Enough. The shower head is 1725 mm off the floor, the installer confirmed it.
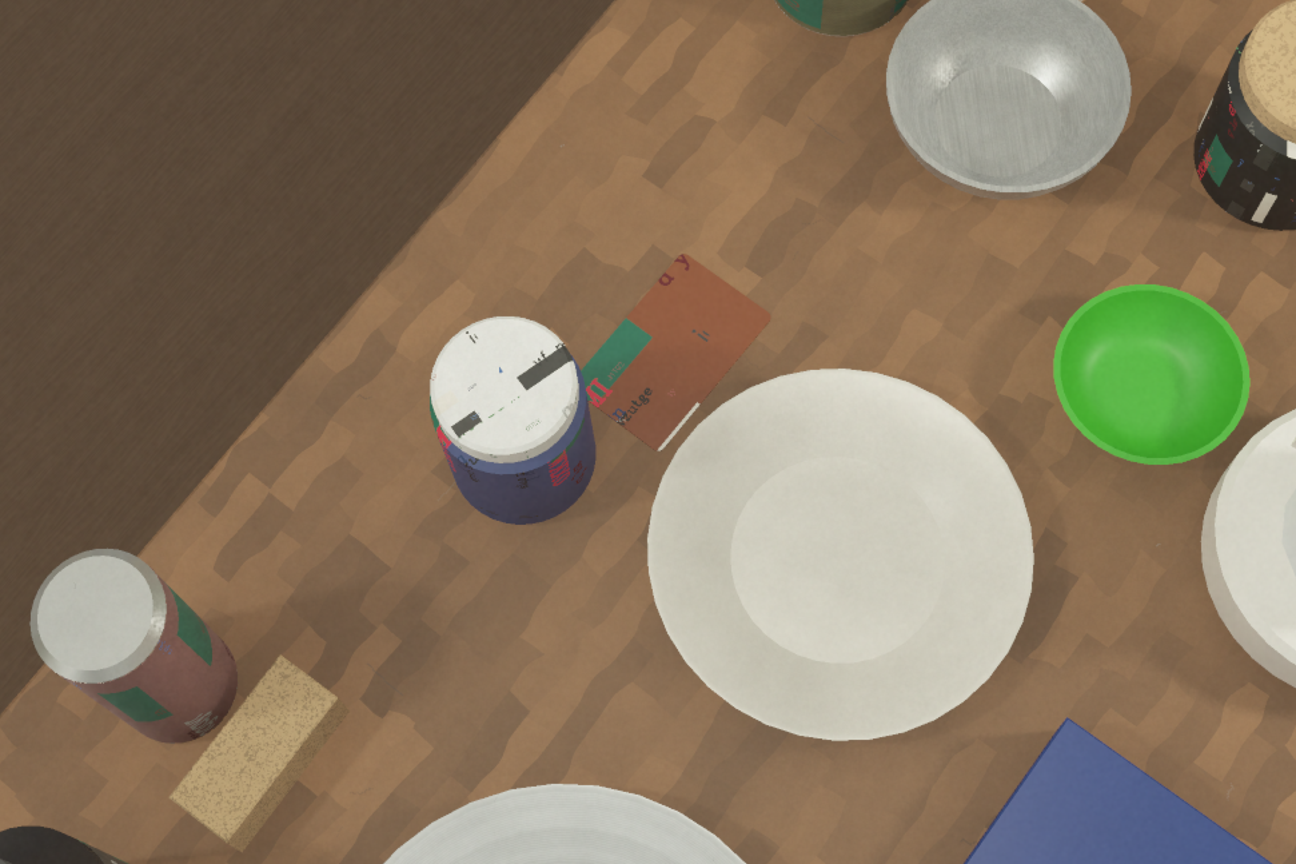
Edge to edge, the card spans 53 mm.
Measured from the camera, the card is 947 mm away.
